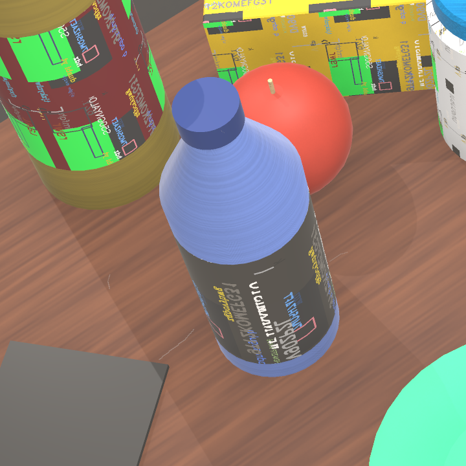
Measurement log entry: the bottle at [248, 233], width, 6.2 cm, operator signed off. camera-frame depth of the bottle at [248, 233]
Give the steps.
Physical size = 6.2 cm, as given
Edge pixels: (177, 244), (313, 208)
Size in the image = sqrt((313 - 177)^2 + (244 - 208)^2) = 141 px
Focal length: about 1450 px
Depth = focal length * physical size / size in the image = 1450 * 6.2 / 141 = 63.8 cm
